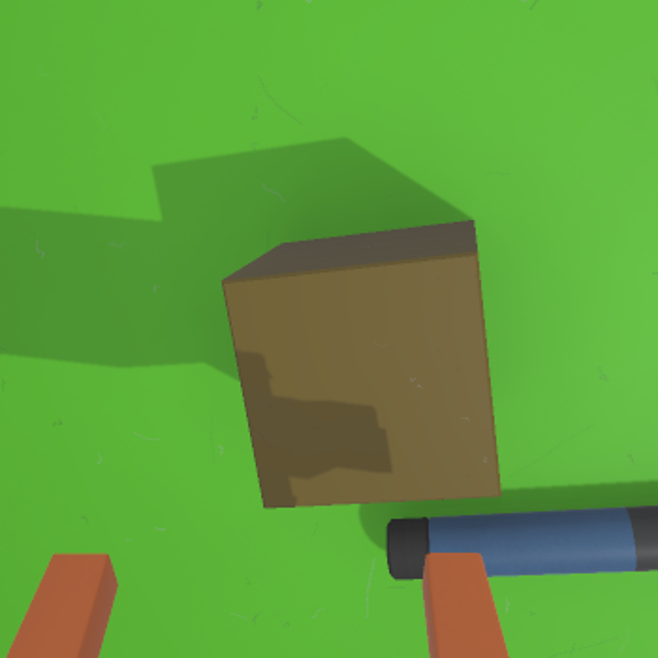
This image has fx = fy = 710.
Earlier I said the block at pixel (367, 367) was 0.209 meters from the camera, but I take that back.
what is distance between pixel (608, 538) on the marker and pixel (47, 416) 0.156 meters
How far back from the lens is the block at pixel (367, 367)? 0.136 meters
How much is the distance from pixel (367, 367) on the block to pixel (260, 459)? 0.03 meters
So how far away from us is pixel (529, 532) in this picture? 0.178 meters
